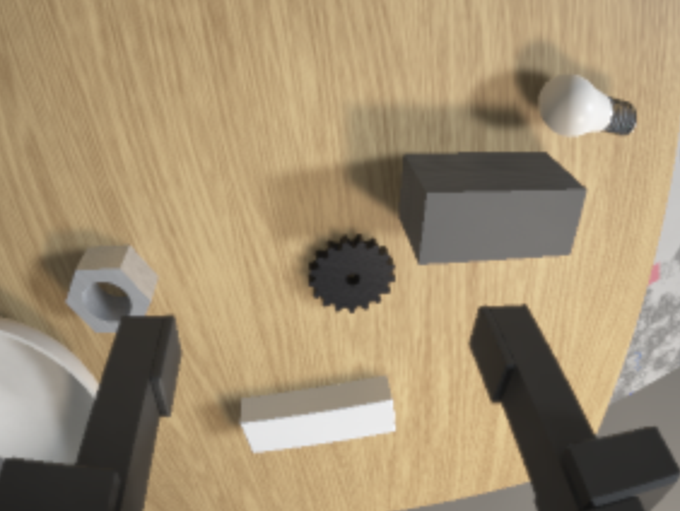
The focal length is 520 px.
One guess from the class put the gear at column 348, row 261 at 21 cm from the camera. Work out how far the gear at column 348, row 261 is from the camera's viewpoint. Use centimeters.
24.6 cm
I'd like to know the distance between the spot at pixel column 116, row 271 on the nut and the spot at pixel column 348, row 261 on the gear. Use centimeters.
10.8 cm
